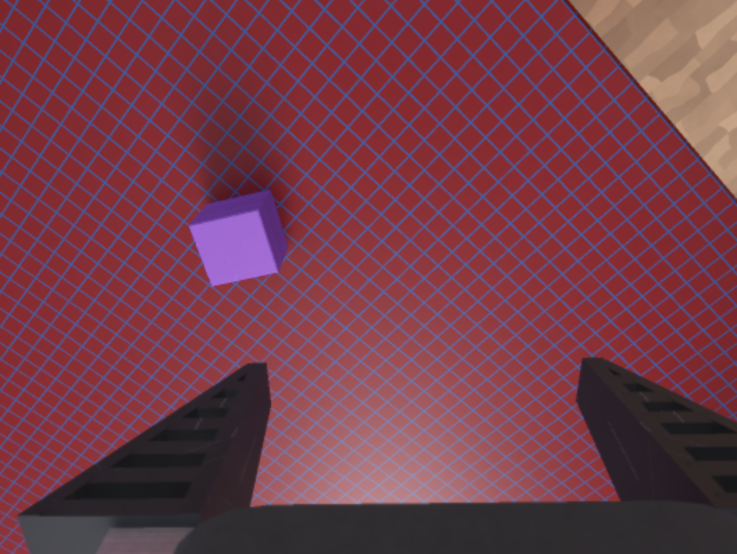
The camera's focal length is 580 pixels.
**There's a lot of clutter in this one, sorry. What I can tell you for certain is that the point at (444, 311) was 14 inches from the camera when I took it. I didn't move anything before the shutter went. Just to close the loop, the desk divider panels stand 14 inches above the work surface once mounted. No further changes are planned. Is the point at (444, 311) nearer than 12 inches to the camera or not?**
no

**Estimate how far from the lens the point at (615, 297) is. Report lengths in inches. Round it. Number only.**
14

